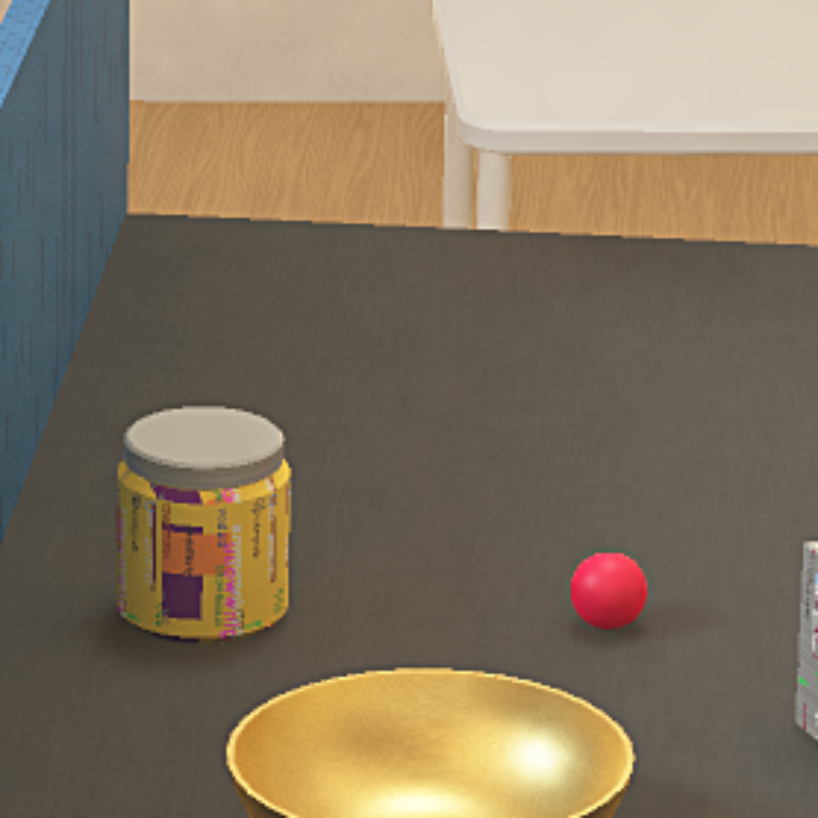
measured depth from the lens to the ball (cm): 296
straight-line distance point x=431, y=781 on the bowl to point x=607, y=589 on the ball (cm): 22
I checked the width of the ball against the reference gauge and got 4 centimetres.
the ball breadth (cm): 4
